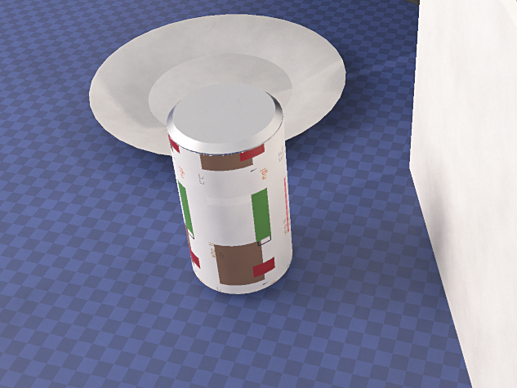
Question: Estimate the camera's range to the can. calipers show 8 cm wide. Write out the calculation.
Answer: Real size = 8.0 cm (given)
Edges: (179, 192), (286, 184)
Size in pixels = sqrt((286 - 179)^2 + (192 - 184)^2) = 107 px
Focal length: about 760 px
Depth = focal length * real size / size in pixels = 760 * 8.0 / 107 = 56.8 cm
